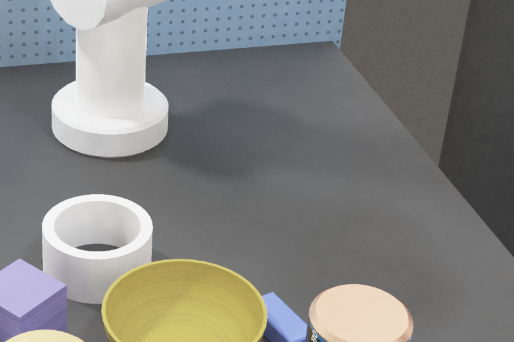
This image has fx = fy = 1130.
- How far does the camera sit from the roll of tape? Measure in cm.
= 102.9
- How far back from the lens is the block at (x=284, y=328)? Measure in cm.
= 91.9
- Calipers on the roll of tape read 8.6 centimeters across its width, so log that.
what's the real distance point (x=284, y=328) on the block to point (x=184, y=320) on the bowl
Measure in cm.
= 7.9
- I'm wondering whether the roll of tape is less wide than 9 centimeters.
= yes
